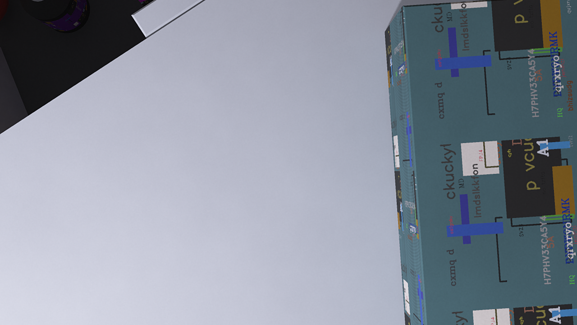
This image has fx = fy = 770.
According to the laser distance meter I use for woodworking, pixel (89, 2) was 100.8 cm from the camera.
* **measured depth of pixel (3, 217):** 39.9 cm
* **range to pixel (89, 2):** 100.8 cm
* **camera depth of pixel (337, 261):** 39.9 cm
